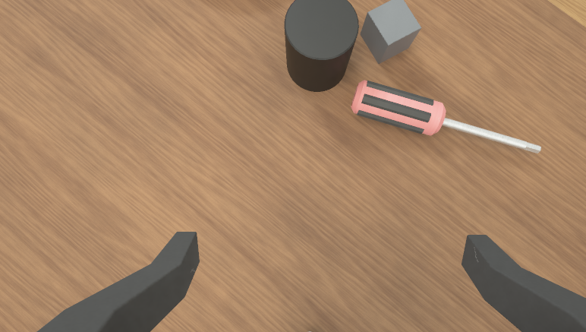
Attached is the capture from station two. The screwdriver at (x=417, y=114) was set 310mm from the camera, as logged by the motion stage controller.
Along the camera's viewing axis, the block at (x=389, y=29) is 313mm out.
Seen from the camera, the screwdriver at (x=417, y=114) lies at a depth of 310mm.
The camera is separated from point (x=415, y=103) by 312mm.
